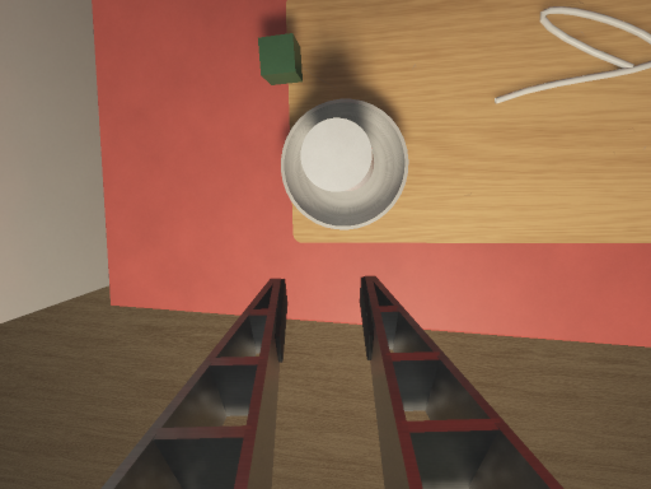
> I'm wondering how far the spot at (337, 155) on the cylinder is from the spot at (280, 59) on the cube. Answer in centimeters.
11.8
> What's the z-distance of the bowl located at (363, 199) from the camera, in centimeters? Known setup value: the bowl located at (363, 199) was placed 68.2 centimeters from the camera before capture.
68.2
